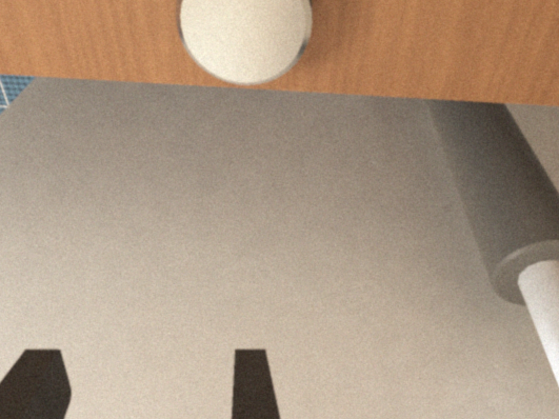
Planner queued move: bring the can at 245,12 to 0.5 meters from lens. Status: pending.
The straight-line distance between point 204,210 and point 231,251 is 0.082 meters.
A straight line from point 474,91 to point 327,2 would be 0.126 meters long.
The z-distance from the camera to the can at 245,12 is 0.29 meters.
